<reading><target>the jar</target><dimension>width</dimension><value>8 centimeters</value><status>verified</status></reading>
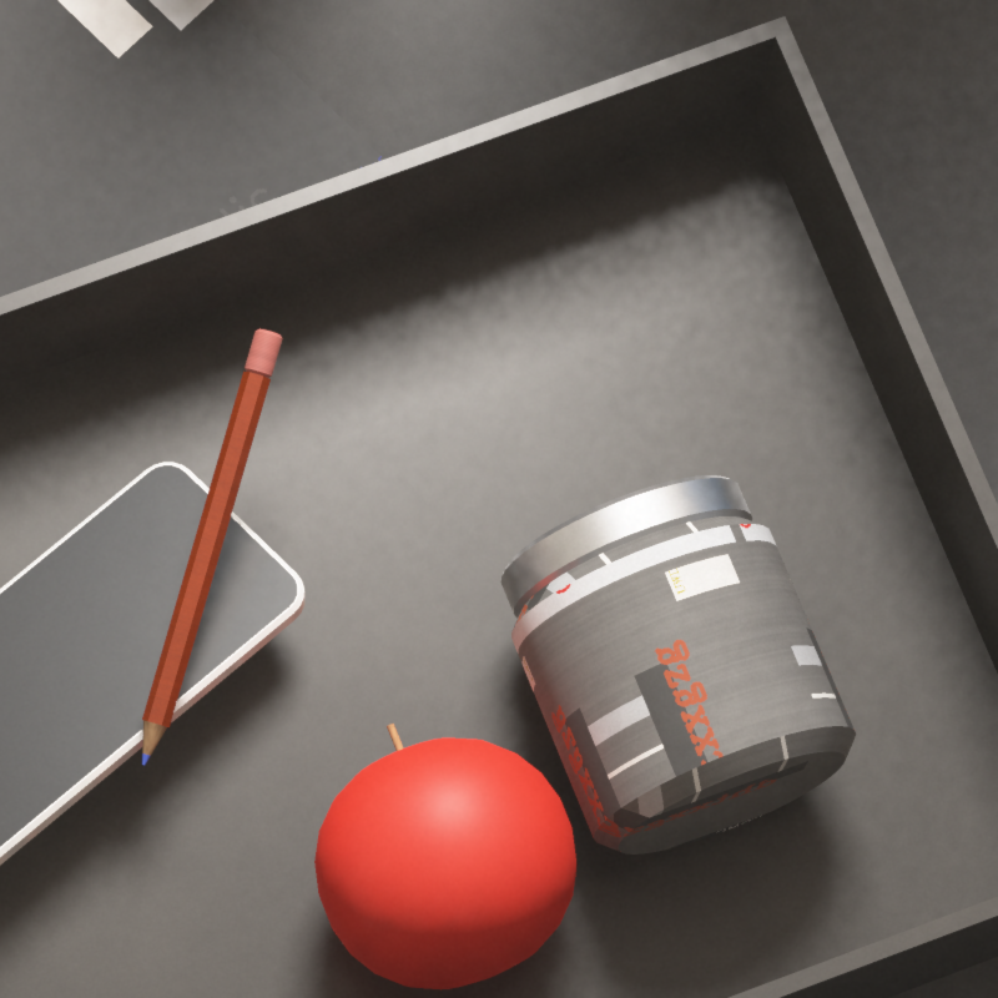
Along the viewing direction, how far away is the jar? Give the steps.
Physical size ≈ 8.0 cm (given)
Opposite edges: (544, 718), (803, 609)
Size in pixels = sqrt((803 - 544)^2 + (718 - 609)^2) = 281 px
Focal length ≈ 6250 px
Distance from the camera = focal length * physical size / size in pixels = 6250 * 8.0 / 281 = 177.9 cm
